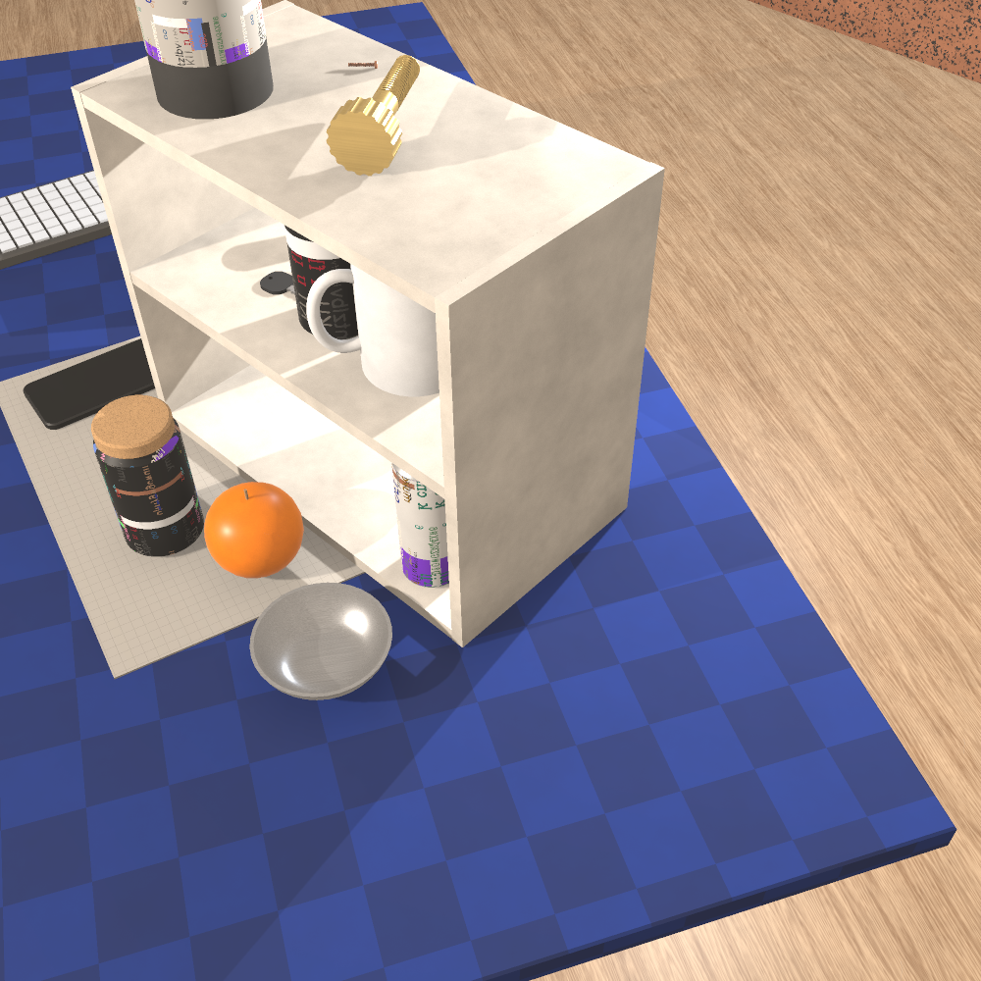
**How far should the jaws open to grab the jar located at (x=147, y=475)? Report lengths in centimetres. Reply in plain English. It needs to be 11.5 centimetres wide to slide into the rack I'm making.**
I'd put it at 6.8 centimetres.

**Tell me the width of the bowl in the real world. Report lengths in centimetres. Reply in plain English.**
Roughly 11 centimetres.

